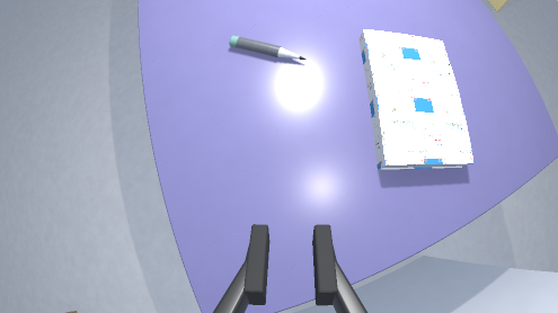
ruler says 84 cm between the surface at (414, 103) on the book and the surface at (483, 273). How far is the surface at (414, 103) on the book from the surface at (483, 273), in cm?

84 centimetres.

